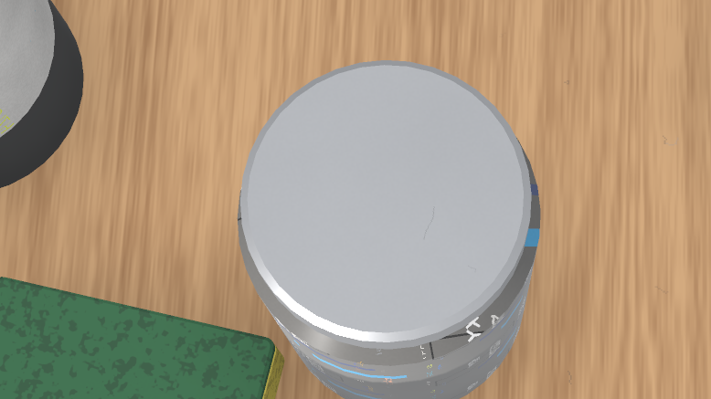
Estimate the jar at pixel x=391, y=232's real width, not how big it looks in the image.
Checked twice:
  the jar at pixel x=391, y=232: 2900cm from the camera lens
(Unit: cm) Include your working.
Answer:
2900cm can't be right, so I'll go by the picture.
Distance ≈ 40.4 cm
Edge pixels: (272, 314), (523, 149)
Size in the image = √((523 - 272)² + (314 - 149)²) = 300 px
Focal length ≈ 1610 px
Physical size = distance · size in the image / focal length = 40.4 · 300 / 1610 = 7.5 cm
